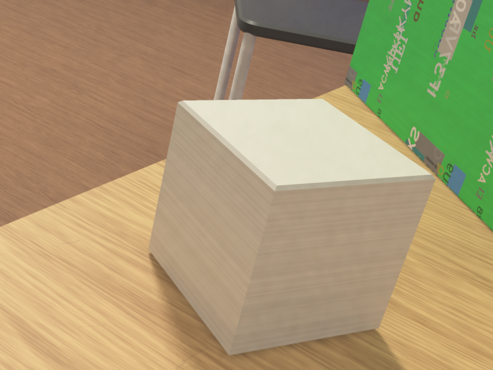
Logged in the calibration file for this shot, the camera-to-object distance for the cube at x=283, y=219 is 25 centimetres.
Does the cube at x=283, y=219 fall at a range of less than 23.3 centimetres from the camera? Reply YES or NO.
NO
